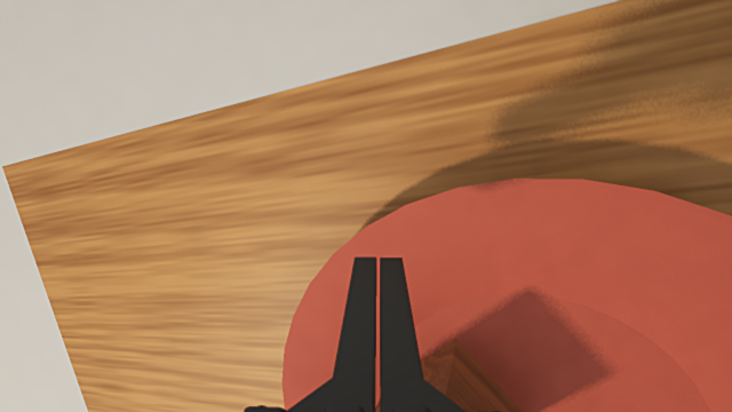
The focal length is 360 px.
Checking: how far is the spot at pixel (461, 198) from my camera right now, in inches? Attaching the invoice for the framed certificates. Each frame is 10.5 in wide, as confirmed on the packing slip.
5.4 in

